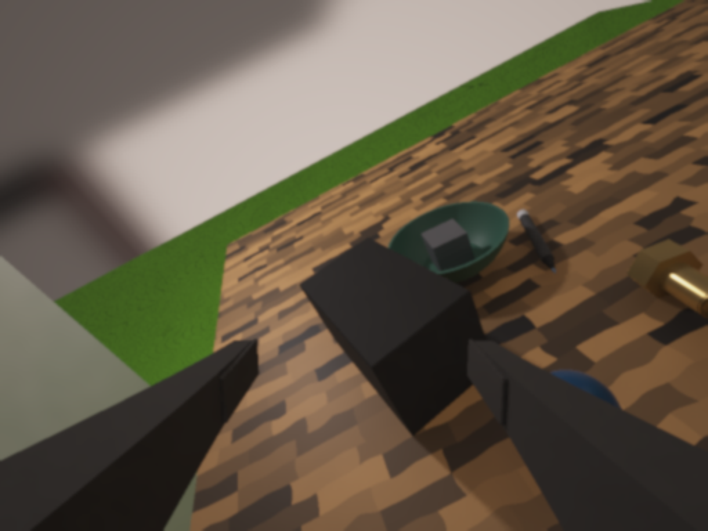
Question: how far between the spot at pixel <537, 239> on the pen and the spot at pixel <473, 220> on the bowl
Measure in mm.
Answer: around 66 mm

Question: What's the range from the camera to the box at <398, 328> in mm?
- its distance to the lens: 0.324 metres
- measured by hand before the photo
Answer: 324 mm

